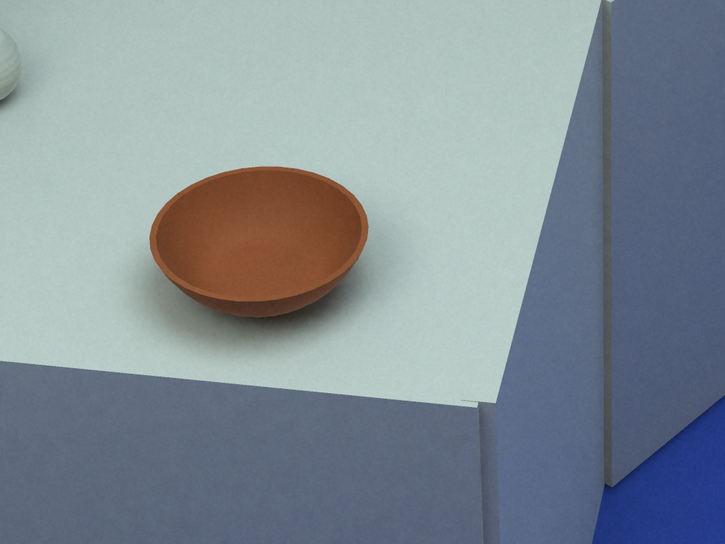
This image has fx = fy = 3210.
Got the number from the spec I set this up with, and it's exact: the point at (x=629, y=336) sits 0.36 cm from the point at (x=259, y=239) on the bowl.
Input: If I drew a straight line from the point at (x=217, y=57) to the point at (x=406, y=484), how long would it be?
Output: about 0.28 metres
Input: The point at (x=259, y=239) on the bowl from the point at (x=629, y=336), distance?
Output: About 0.36 metres, going by the photo. Is 0.36 cm a typo?
